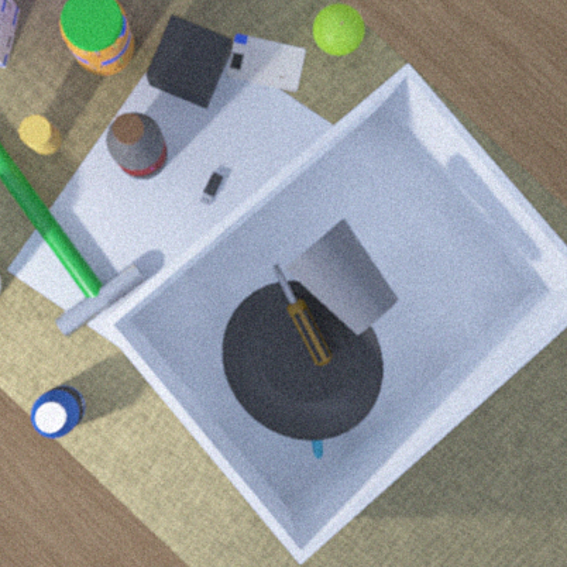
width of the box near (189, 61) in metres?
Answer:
0.08 m
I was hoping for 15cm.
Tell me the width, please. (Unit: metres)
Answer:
0.08 m
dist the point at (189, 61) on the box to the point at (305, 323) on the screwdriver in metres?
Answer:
0.32 m
